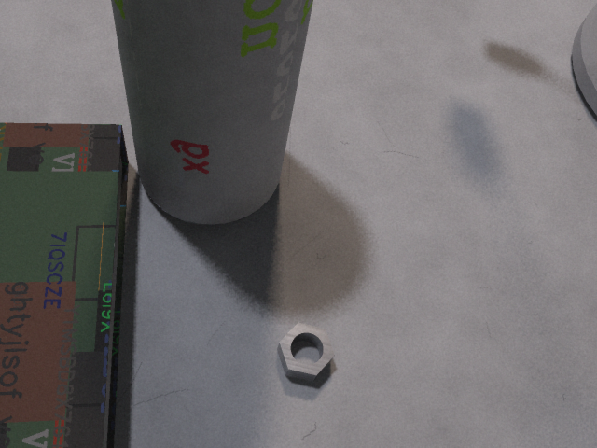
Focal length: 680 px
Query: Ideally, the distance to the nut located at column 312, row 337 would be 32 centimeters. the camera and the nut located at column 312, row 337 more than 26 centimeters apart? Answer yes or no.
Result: no
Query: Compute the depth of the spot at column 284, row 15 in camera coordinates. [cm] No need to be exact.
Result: 16
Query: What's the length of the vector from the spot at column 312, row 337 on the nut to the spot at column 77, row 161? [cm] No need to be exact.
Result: 10
